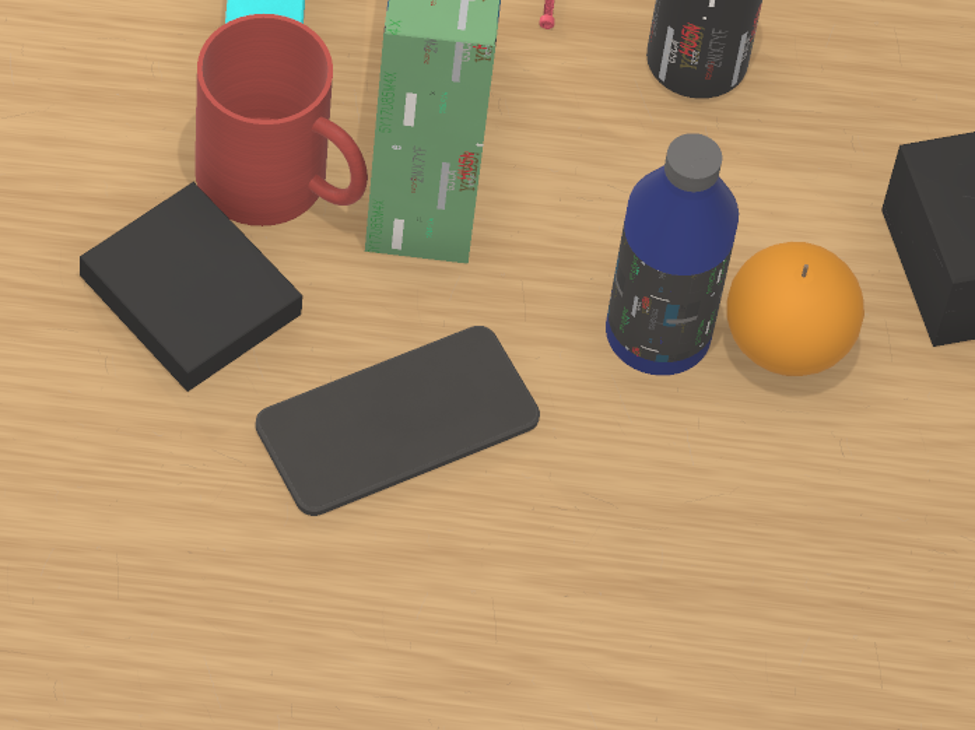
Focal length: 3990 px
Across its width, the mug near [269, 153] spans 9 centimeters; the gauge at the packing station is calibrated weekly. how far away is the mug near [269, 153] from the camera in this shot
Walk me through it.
True span ≈ 9.0 cm (given)
Opposite edges: (195, 138), (330, 101)
Span in the image = √((330 − 195)² + (138 − 101)²) = 140 px
Depth = focal length × true span / span in the image = 3990 × 9.0 / 140 = 256.5 cm
